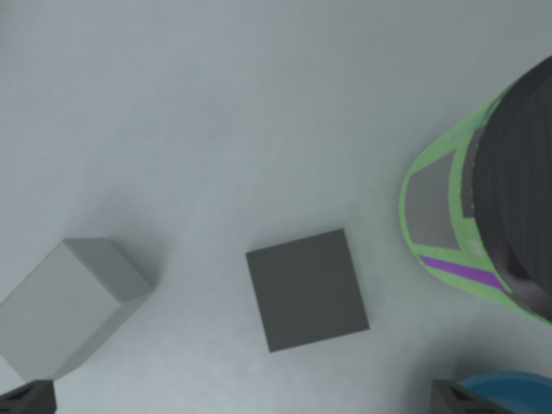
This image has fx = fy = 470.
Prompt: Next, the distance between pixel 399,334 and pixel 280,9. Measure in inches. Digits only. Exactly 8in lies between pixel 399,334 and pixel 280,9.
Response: 8

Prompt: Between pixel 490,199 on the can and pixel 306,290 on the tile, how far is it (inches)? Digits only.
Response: 6

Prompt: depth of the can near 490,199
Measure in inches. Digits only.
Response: 5

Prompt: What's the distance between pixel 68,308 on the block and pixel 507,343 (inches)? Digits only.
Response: 9

